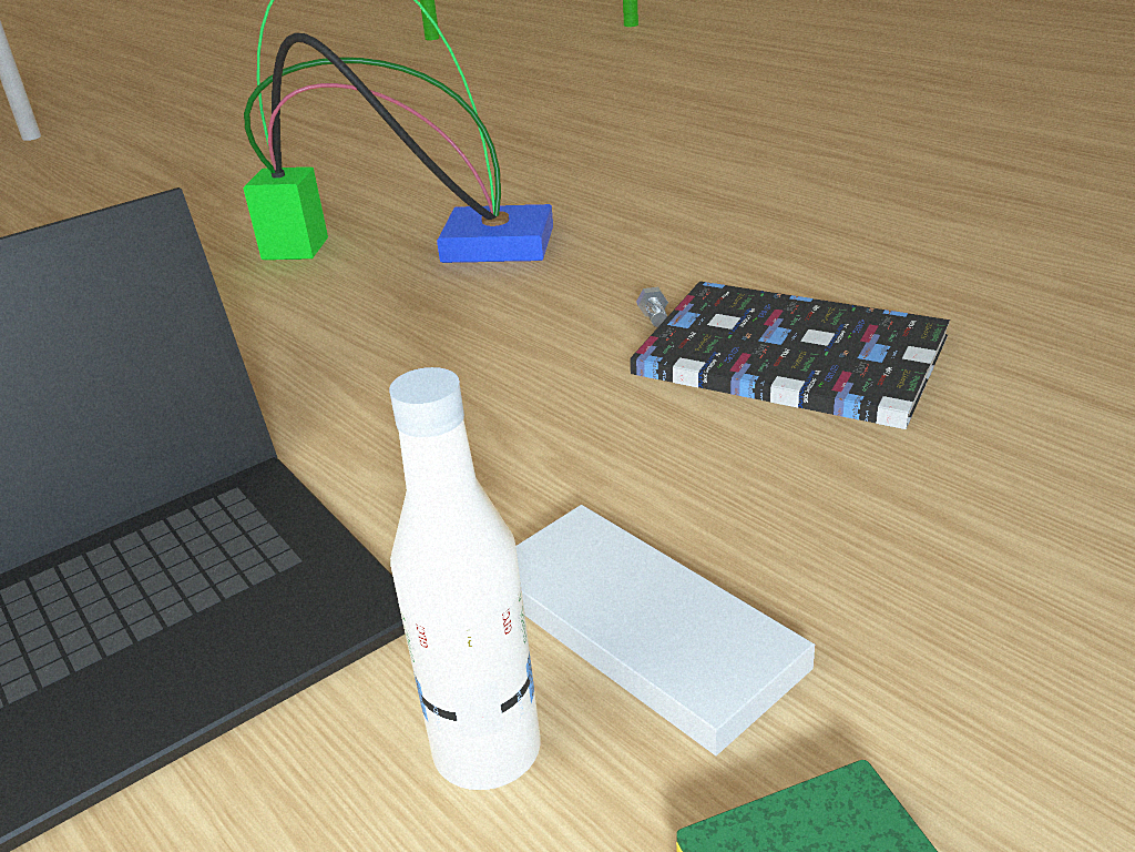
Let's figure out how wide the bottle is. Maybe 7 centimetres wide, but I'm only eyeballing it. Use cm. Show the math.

Distance from the camera ≈ 48.6 cm
Opposite edges: (397, 591), (517, 565)
Span in pixels = √((517 − 397)² + (591 − 565)²) = 123 px
Focal length ≈ 1040 px
Physical span = distance from the camera × span in pixels ÷ focal length = 48.6 × 123 ÷ 1040 = 5.7 cm
